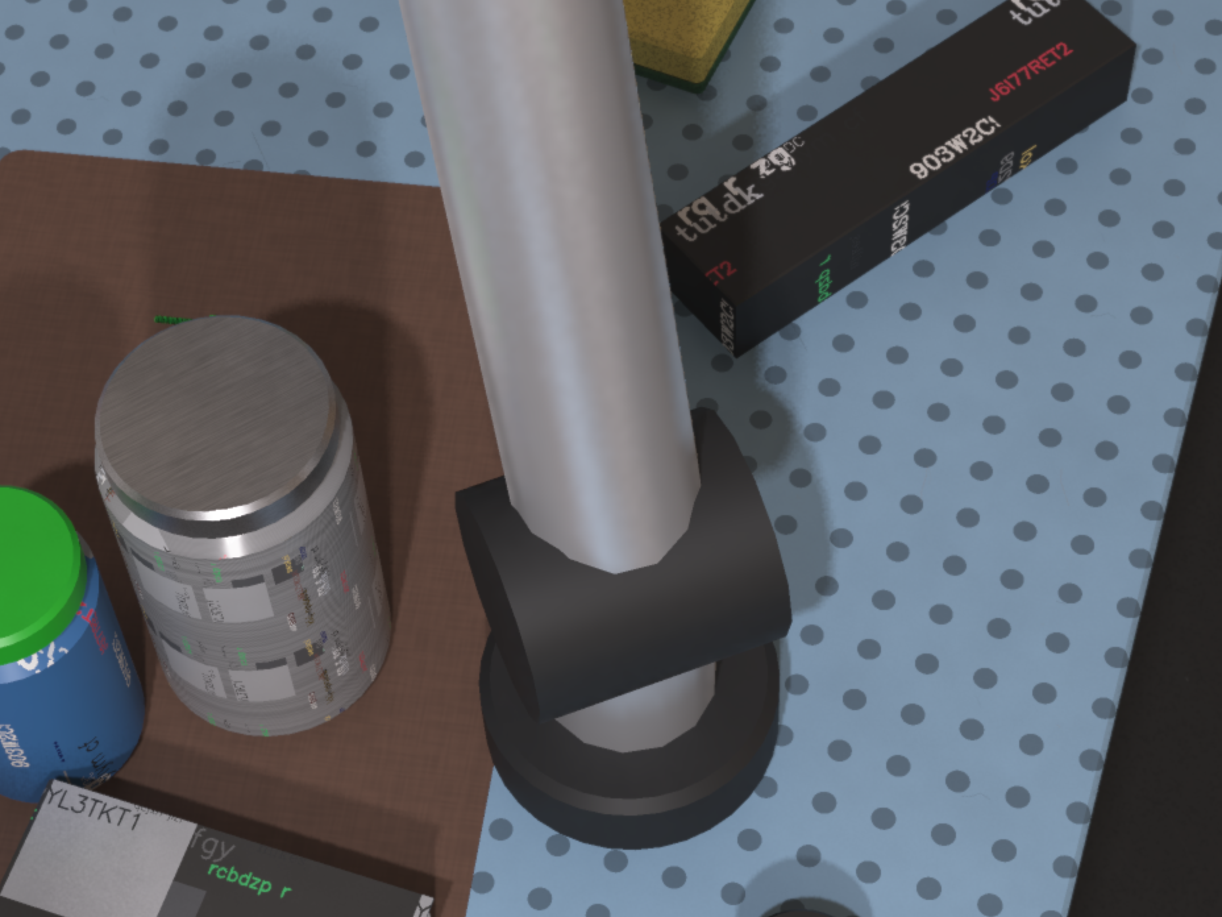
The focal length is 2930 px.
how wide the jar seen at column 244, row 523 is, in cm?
8.1 centimetres
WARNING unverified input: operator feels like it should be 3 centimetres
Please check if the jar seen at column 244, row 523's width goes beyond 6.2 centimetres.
yep
